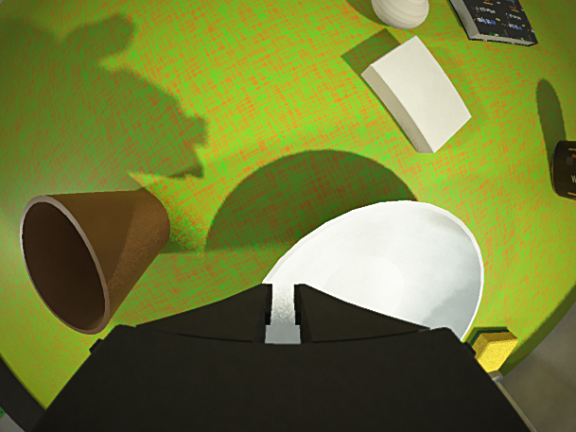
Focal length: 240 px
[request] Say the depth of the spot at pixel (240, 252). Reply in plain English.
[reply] It's 177mm away.
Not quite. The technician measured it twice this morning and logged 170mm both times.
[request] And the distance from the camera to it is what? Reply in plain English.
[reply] That's 170mm.
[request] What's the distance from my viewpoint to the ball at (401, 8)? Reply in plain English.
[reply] It's 100mm away.
